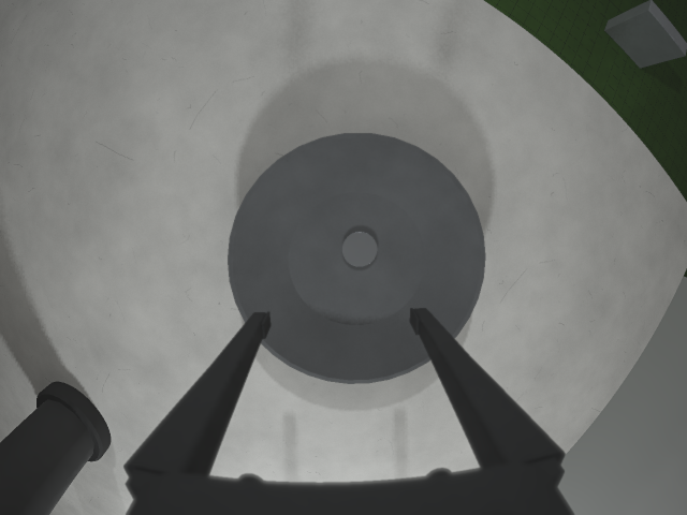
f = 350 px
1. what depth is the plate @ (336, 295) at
About 223mm from the camera.
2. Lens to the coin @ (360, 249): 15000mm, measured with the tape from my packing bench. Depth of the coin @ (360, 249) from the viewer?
15000mm can't be right. It looks like about 214mm.
